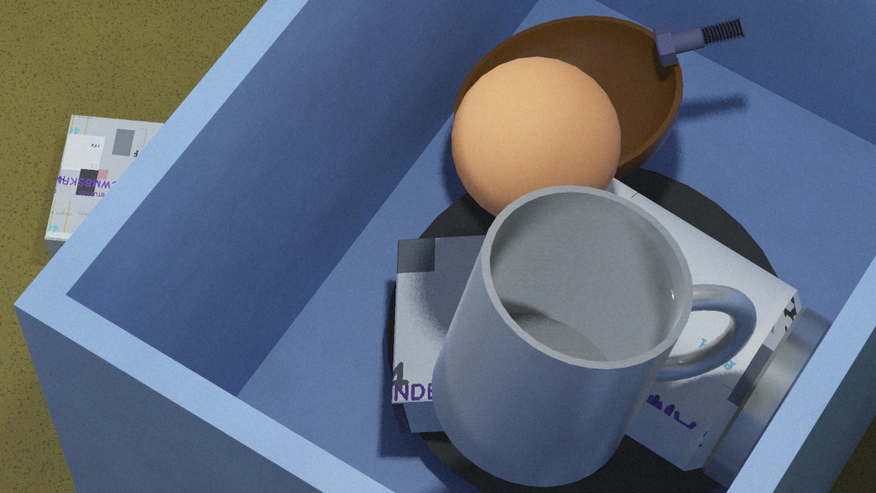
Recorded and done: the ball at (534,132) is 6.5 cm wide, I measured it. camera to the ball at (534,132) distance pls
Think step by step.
Physical span = 6.5 cm (your figure)
Opposite edges: (452, 151), (615, 111)
Span in pixels = √((615 - 452)² + (151 - 111)²) = 168 px
Focal length ≈ 2260 px
Distance from the camera = focal length · physical span / span in pixels = 2260 · 6.5 / 168 = 87.4 cm
